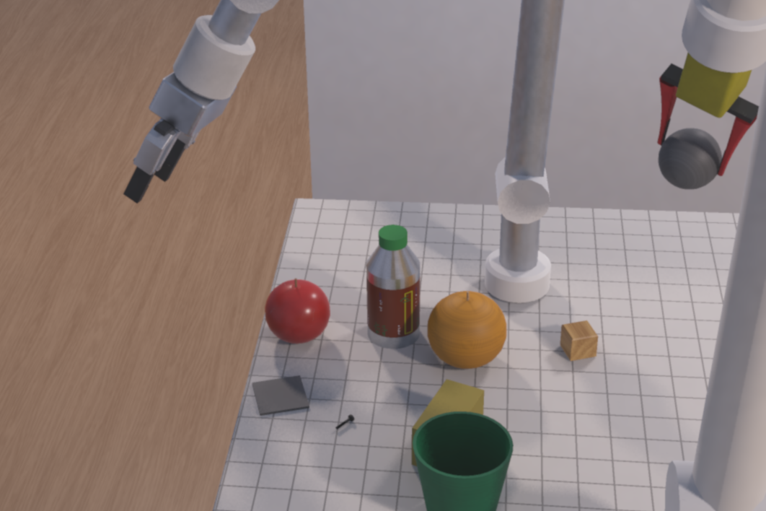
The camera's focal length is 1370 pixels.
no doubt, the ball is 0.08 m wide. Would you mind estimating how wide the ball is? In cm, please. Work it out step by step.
Real size = 8.0 cm (your figure)
Answer: 8.0 cm
